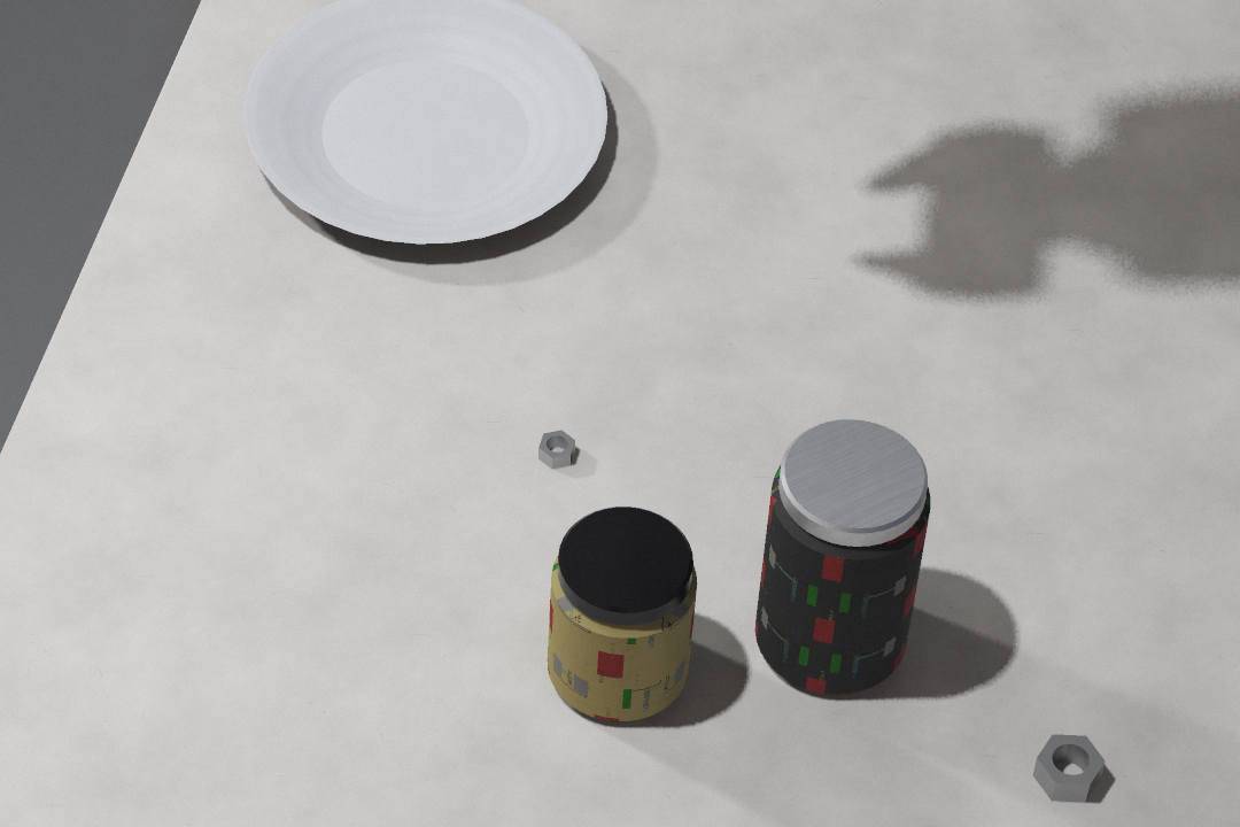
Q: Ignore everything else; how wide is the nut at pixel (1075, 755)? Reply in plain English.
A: Just about 0.04 m.
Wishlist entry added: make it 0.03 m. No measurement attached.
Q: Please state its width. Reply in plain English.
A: Somewhere near 0.04 m.
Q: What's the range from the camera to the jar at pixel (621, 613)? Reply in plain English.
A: Looks like 1.92 m.
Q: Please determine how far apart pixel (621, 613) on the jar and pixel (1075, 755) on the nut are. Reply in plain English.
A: approx 0.27 m
